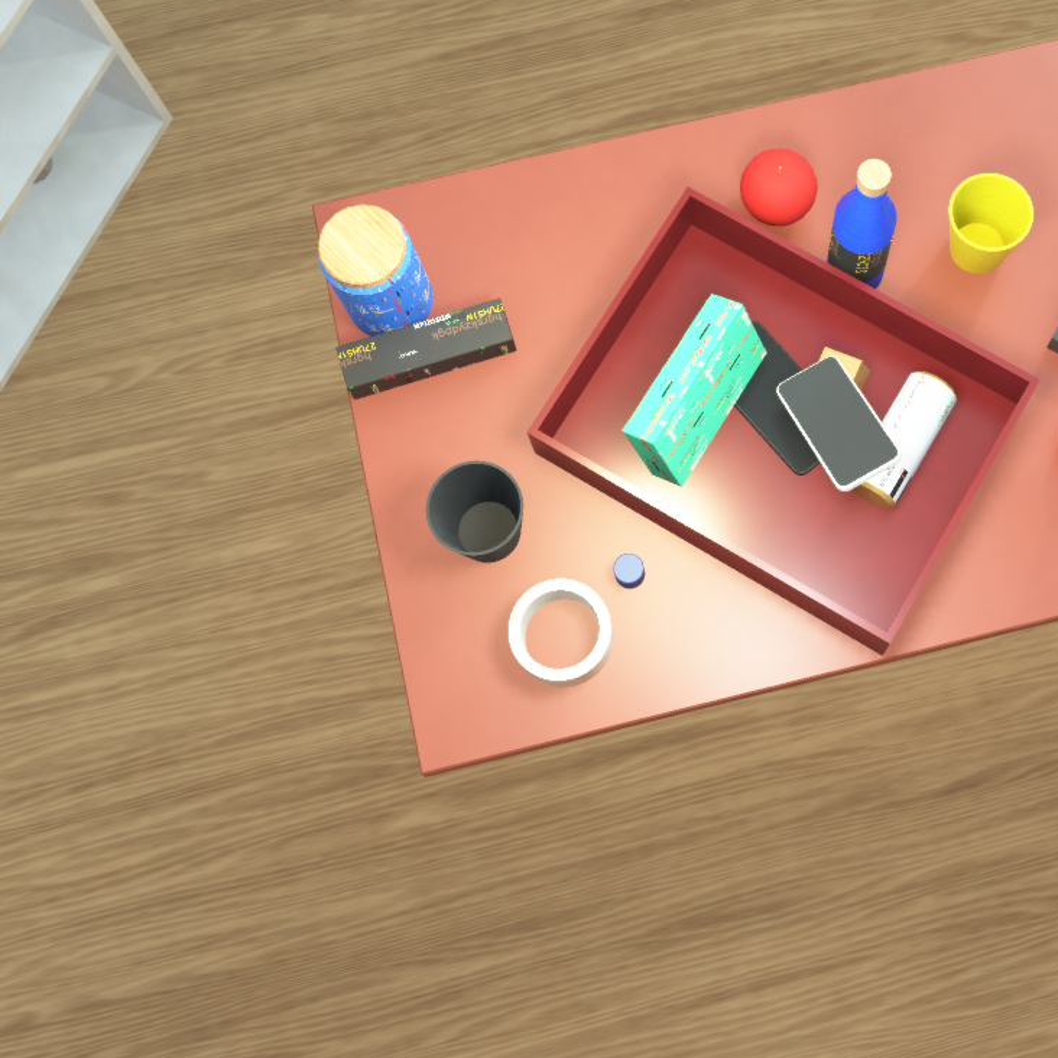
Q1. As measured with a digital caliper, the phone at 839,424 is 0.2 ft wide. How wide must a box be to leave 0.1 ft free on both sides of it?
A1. That would be 0.4 ft.

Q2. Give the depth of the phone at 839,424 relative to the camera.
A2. The phone at 839,424 has a depth from the camera of 4.7 ft.

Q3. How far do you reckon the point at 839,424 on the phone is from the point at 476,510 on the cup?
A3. Taking depth into account, the point at 839,424 on the phone and the point at 476,510 on the cup are 1.1 ft apart.

